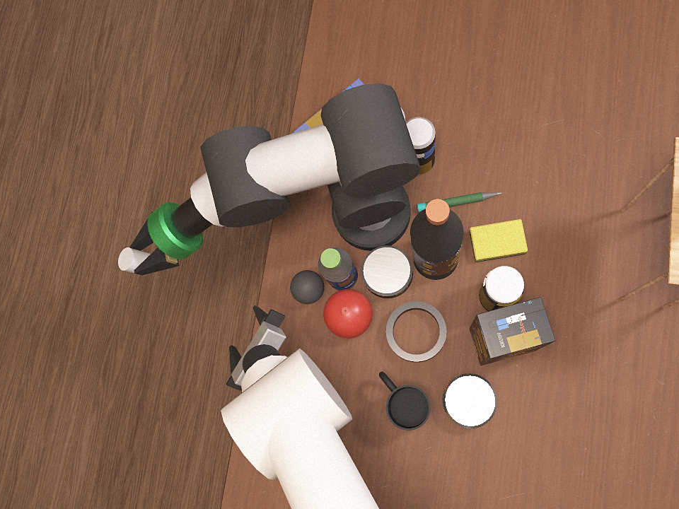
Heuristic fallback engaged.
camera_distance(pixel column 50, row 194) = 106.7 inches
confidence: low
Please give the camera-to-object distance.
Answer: about 80.2 inches
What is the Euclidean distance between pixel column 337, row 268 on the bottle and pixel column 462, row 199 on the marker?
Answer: about 10.4 inches
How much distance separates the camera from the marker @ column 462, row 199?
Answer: about 46.7 inches
